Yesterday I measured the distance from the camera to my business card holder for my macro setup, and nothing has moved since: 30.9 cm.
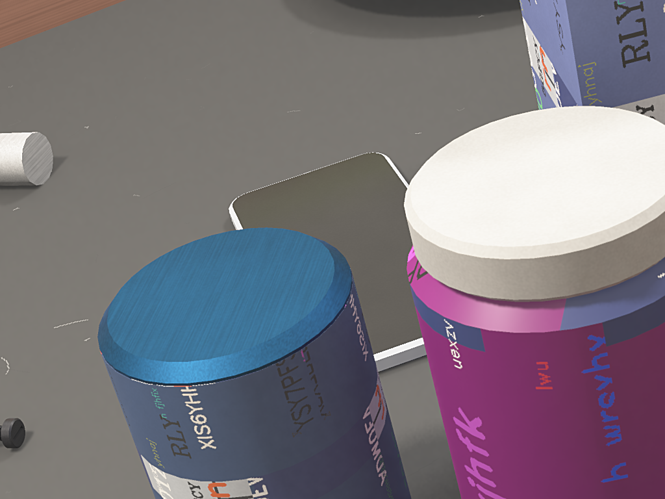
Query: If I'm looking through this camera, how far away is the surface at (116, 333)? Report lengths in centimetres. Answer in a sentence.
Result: That's 42.1 cm.
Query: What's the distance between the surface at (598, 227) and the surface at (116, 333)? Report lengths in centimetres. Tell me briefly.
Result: 14.8 cm or so.
